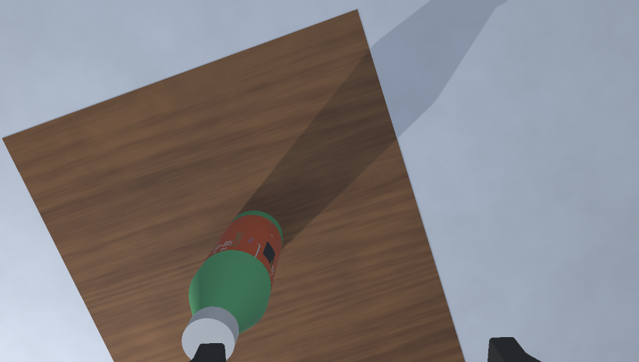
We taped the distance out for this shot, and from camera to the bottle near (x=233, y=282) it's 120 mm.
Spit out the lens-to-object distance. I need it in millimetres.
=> The stated value is 120 mm.
